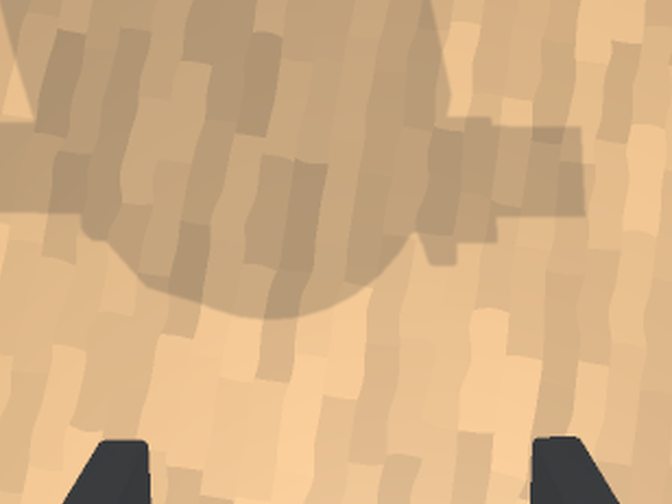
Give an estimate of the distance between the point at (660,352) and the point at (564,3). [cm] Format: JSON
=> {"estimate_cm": 10}
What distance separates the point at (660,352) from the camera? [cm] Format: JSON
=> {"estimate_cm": 24.8}
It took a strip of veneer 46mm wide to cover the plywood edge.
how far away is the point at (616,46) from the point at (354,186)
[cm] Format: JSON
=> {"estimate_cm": 8.3}
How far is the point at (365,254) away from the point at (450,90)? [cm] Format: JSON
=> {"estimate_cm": 5.2}
